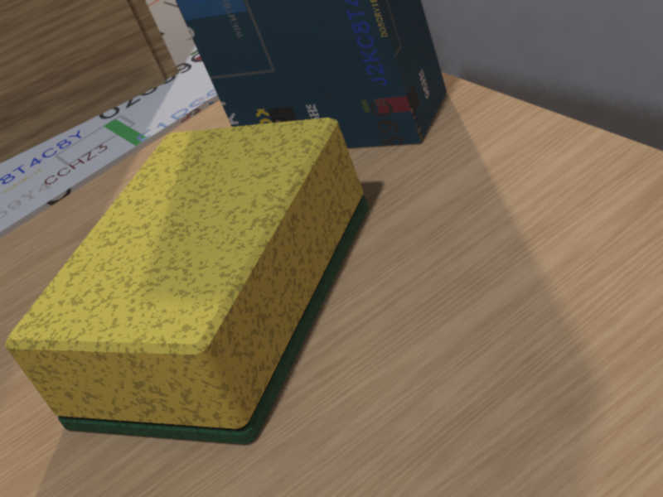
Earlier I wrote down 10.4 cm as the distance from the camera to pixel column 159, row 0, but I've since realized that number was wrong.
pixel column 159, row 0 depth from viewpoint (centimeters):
61
